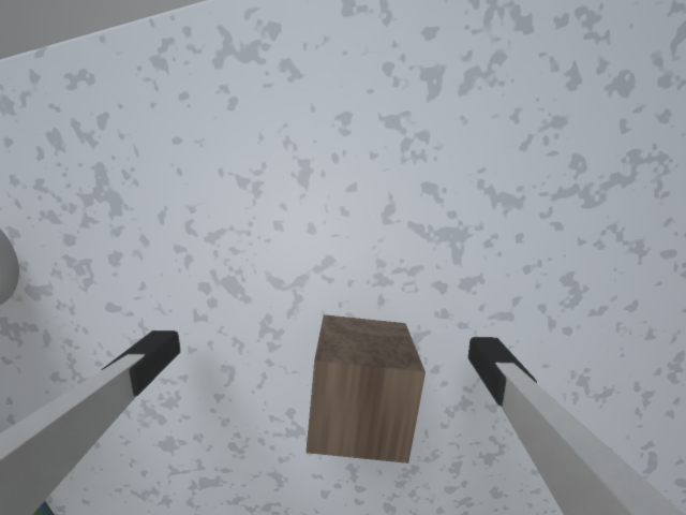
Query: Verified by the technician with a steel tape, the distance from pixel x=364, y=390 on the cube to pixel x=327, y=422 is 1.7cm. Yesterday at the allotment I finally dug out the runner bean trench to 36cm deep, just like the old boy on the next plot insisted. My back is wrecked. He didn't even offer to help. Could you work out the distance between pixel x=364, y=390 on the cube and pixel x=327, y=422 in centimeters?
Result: 1.7cm
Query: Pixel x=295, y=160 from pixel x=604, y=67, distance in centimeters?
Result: About 11.1cm
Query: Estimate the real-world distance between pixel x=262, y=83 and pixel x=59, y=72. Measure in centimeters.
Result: About 7.2cm
